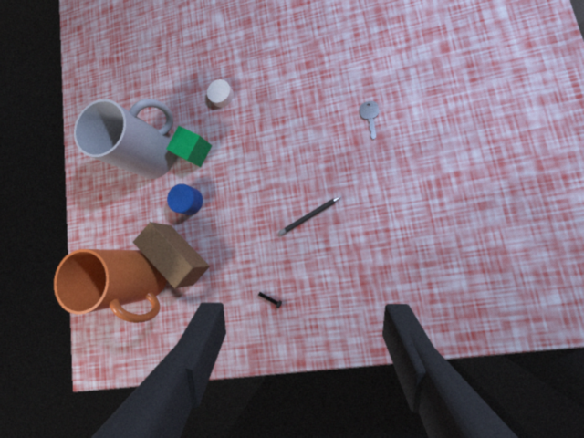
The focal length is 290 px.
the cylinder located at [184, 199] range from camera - 40.4 centimeters
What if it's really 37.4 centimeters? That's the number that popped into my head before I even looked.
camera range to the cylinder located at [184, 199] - 40.4 centimeters
